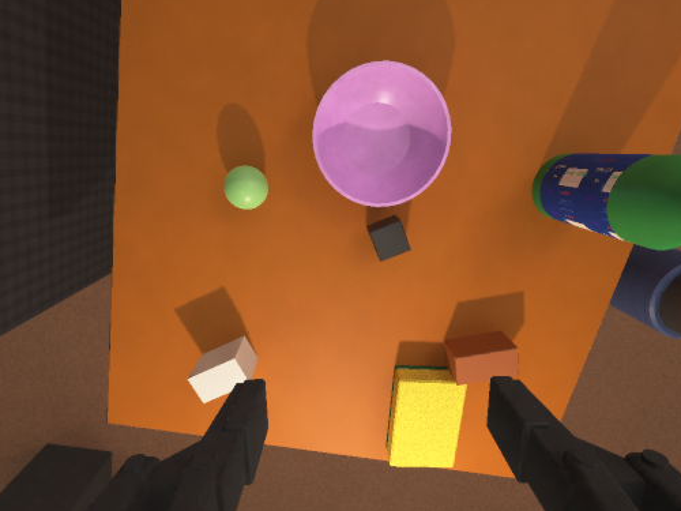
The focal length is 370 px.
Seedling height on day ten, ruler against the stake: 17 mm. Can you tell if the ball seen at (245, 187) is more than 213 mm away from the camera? yep
